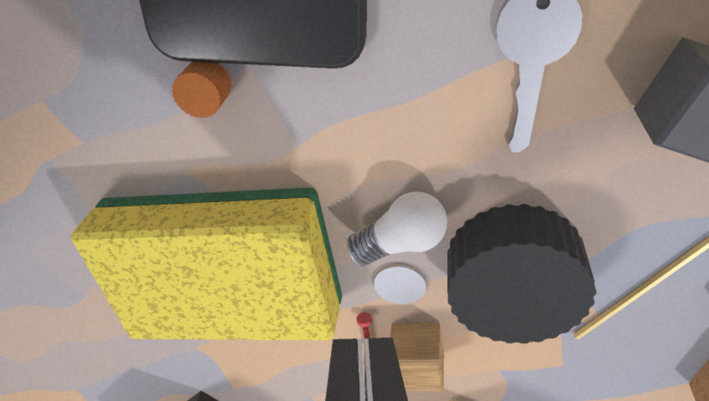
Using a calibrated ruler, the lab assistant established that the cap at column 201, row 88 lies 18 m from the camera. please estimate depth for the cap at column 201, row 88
I think there's been a mix-up: it looks like 18.5 cm, not 18 m.

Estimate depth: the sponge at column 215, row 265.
21.5 cm

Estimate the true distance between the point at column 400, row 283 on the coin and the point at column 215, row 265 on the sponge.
7.9 cm

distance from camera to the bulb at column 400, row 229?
19.9 cm

